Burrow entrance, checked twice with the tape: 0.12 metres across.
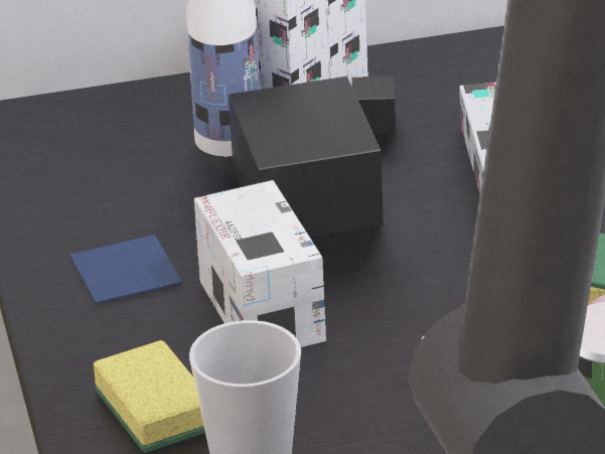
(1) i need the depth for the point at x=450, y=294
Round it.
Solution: 3 metres
